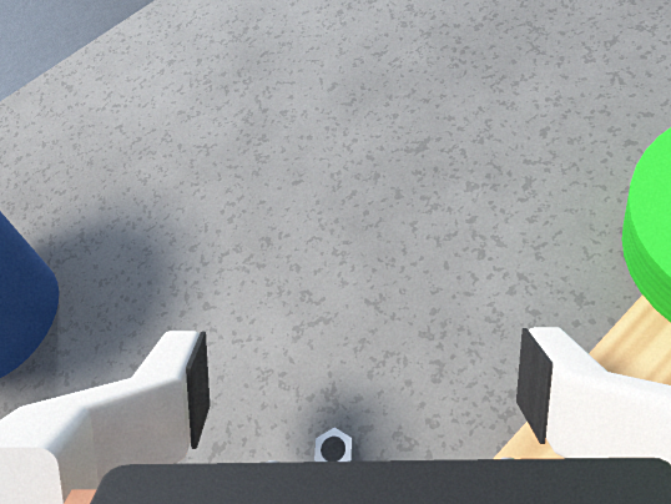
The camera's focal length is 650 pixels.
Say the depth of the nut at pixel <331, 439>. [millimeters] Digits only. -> 170
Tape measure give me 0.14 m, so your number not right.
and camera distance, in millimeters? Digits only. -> 140
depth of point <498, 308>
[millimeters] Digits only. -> 148
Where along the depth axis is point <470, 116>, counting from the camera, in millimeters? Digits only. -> 179
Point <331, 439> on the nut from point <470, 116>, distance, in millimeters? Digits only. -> 95
